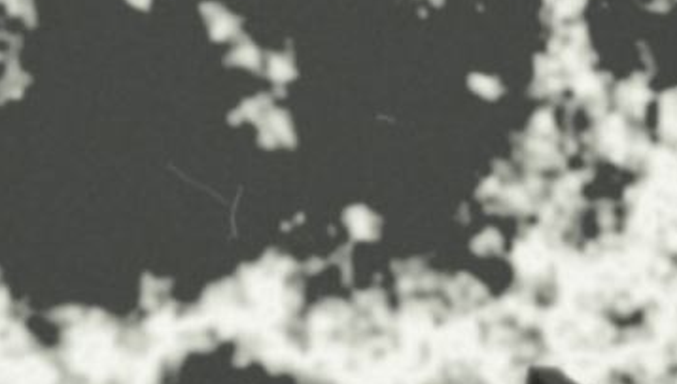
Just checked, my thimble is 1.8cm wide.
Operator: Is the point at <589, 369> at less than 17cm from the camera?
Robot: no
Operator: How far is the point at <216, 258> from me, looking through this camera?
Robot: 19cm.
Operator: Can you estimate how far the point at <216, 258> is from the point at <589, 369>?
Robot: Close to 7cm.
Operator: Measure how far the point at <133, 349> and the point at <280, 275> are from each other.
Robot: They're about 3cm apart.
